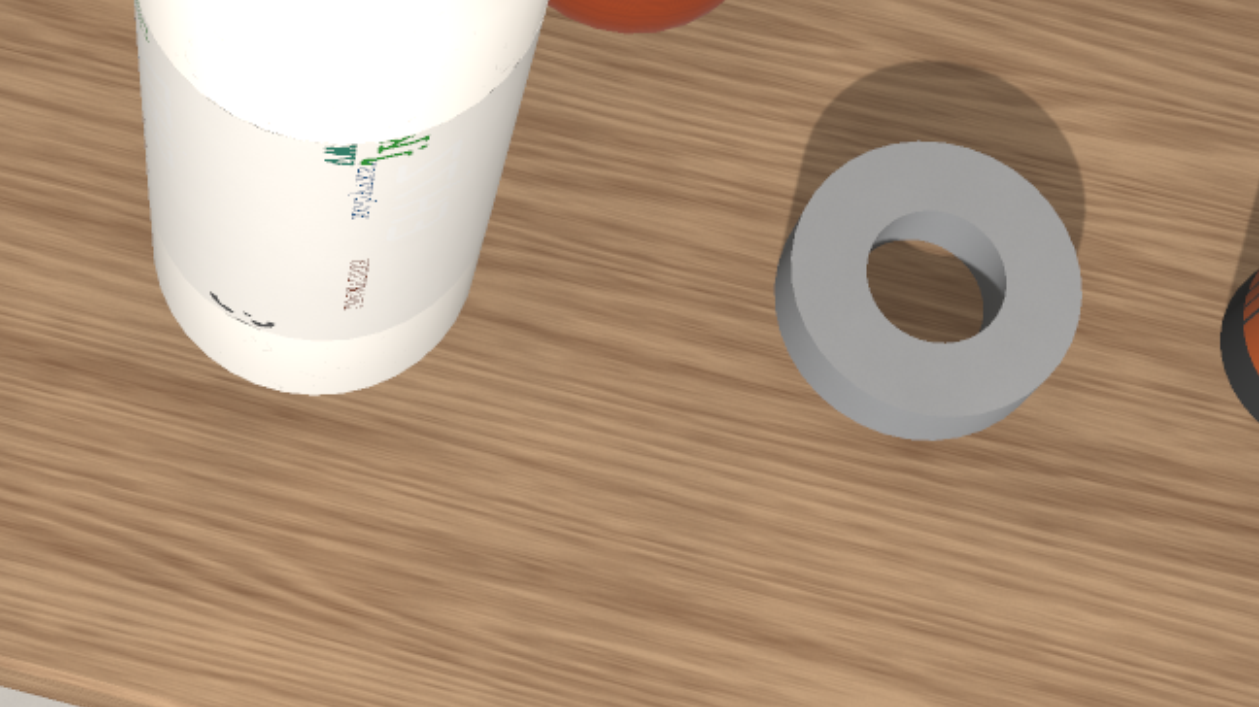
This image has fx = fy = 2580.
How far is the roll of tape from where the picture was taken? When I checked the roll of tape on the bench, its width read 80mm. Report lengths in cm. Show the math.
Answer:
Actual size = 8.0 cm (your figure)
Edges: (820, 394), (1030, 184)
Apparent size = √((1030 - 820)² + (394 - 184)²) = 297 px
Depth = focal length × actual size / apparent size = 2580 × 8.0 / 297 = 69.5 cm
